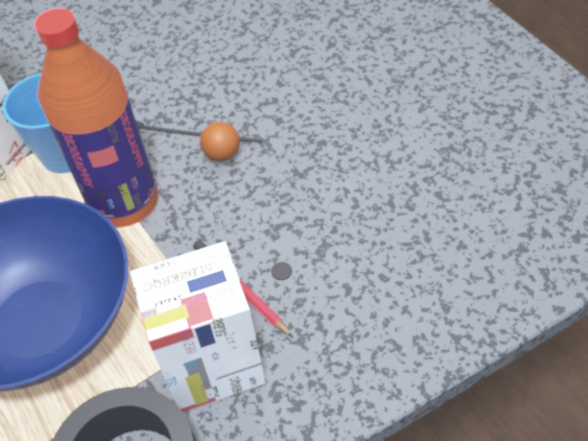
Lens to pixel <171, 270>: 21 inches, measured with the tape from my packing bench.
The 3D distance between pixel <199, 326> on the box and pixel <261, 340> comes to 5 inches.
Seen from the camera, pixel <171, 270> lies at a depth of 21 inches.
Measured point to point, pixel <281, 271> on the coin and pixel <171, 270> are 6 inches apart.
